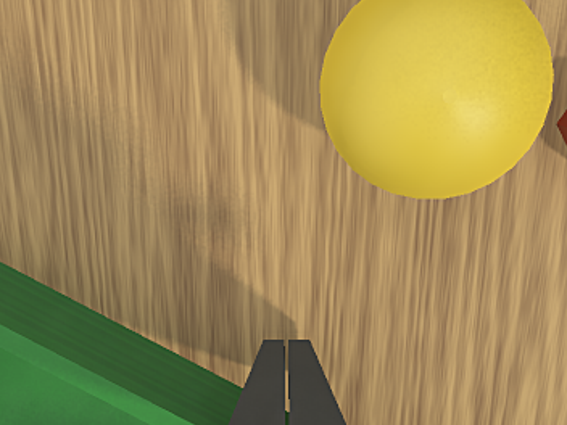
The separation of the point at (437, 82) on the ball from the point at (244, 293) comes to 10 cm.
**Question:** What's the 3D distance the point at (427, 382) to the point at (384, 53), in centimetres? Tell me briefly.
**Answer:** It comes to 11.7 cm.

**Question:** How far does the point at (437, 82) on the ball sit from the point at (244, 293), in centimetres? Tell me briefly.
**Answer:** The stated value is 10 cm.

